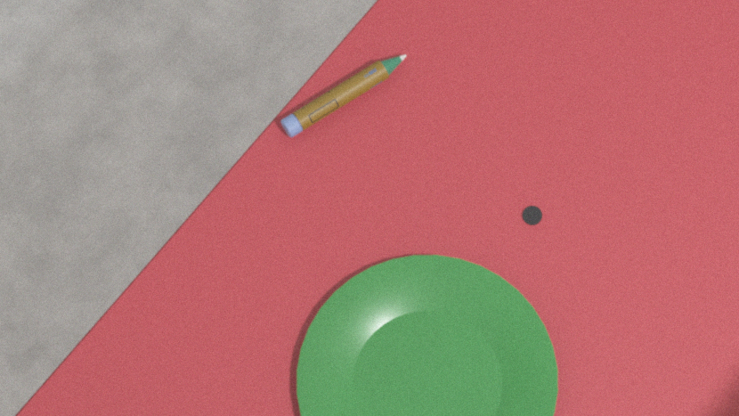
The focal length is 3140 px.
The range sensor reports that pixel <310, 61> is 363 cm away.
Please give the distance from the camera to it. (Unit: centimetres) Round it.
The answer is 363 cm.
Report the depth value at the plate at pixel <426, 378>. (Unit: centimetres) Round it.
It's 282 cm away.
